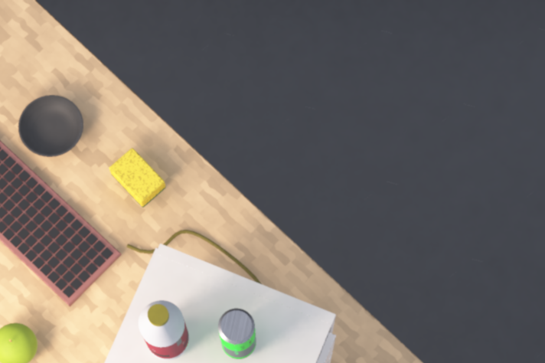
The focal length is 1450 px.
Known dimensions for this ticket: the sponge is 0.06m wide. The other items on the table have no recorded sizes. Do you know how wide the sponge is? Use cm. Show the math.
Real size = 6.0 cm (your figure)
So the width is 6.0 cm.
